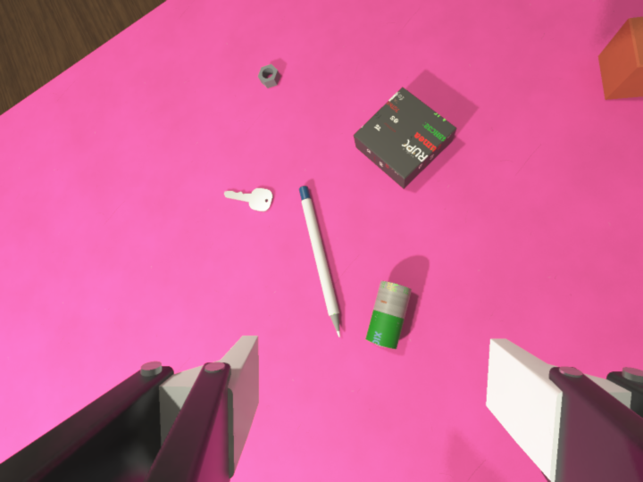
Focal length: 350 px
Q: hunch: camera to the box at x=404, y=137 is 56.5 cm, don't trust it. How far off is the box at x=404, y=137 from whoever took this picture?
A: 29.9 cm.
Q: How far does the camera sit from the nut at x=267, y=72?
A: 36.7 cm.
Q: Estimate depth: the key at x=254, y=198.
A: 34 cm.
